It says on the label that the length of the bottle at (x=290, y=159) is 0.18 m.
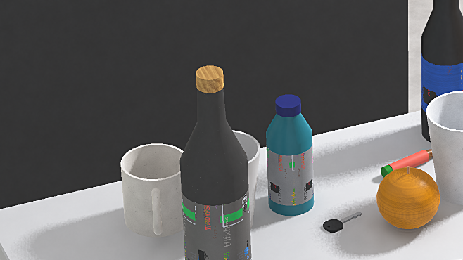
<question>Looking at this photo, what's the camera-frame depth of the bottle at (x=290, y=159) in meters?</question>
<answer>4.38</answer>
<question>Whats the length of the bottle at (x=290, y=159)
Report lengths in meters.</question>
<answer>0.18</answer>
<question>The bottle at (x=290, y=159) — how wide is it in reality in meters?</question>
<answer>0.06</answer>
